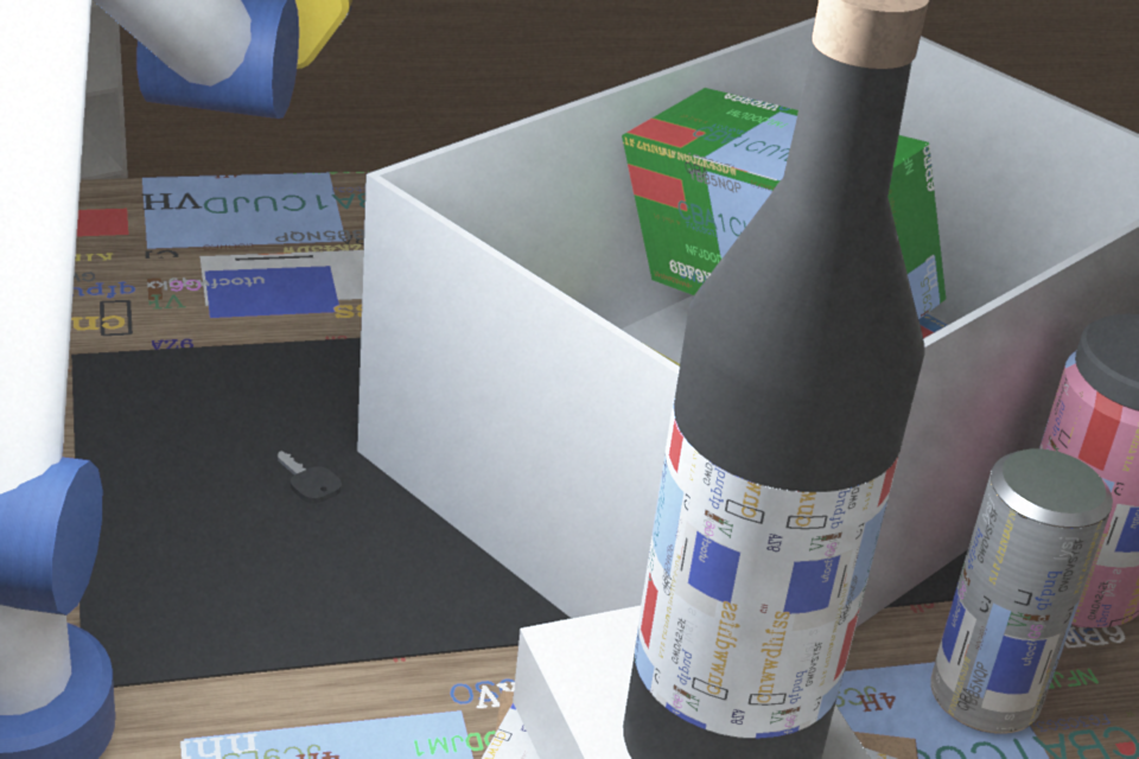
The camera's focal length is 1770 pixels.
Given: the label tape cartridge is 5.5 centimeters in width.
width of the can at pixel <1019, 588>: 5.2 centimeters
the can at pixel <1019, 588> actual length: 13.8 centimeters
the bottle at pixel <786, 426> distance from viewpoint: 53.9 centimeters
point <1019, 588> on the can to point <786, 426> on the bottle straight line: 28.1 centimeters
